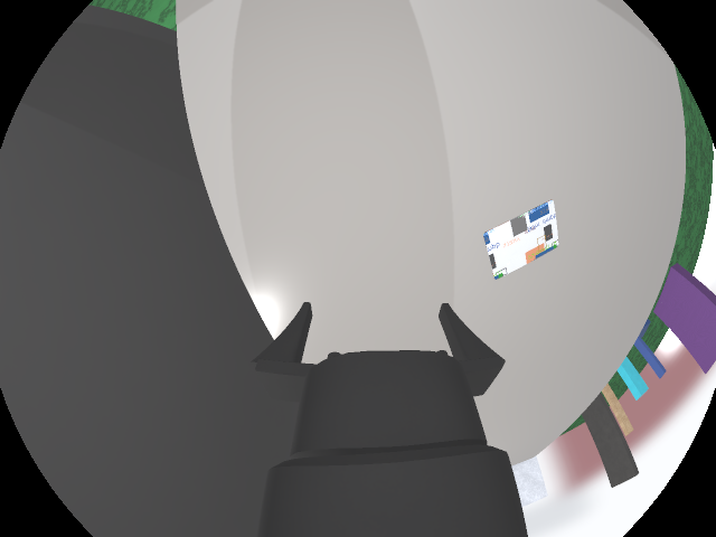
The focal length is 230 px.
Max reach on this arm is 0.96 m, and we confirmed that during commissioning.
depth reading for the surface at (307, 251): 0.2 m
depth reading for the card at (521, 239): 0.183 m
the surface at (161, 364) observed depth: 0.265 m
